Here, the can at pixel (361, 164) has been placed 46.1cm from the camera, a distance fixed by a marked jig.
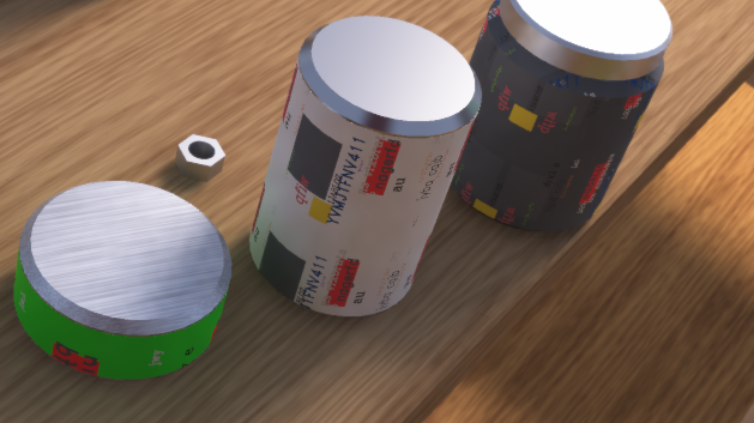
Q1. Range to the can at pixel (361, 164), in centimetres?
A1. 46.1cm

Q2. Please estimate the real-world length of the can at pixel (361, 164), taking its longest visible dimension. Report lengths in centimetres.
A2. approx. 10.4cm

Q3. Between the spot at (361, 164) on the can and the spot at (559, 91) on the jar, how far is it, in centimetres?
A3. approx. 9.6cm

